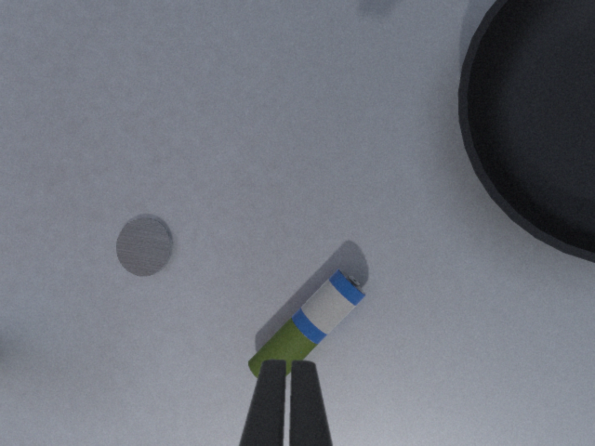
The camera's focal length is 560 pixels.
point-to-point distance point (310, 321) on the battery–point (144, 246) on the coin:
77 mm
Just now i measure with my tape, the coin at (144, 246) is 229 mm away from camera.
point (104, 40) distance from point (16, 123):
54 mm
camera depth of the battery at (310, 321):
202 mm
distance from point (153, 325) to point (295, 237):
69 mm
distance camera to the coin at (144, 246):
229 mm
